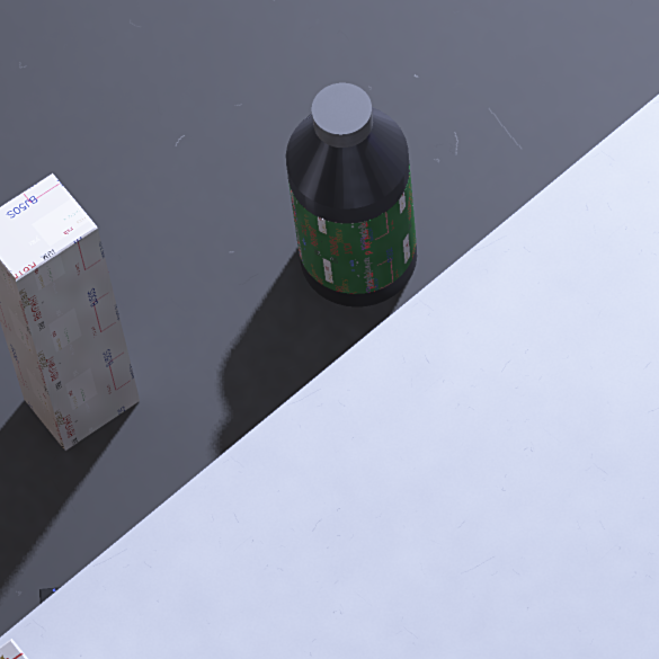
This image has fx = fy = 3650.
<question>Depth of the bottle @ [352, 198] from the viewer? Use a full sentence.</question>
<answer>The distance between the lens and the bottle @ [352, 198] is 184 centimeters.</answer>
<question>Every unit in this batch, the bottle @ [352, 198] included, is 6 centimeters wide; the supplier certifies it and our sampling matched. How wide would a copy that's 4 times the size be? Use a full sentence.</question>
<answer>It works out to 24 centimeters.</answer>
